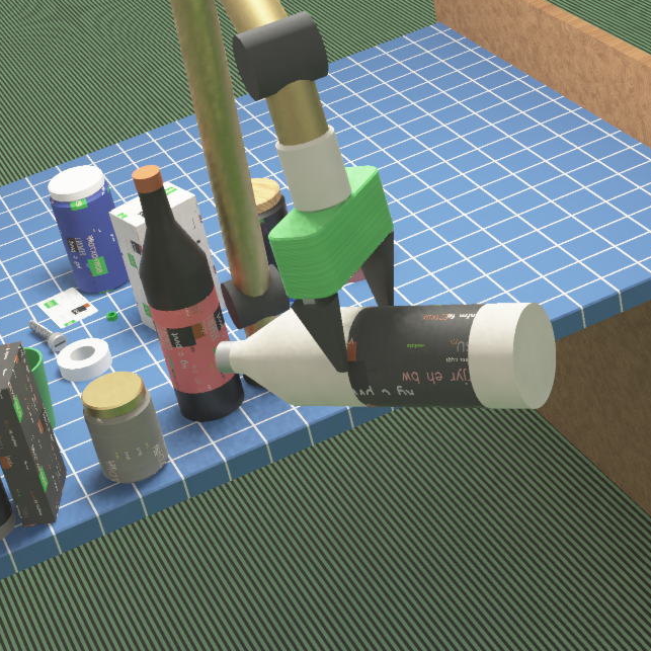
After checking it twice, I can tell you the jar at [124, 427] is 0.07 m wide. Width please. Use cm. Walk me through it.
Physical size ≈ 7.0 cm (given)
There's nothing to calculate: the width is 7.0 cm.
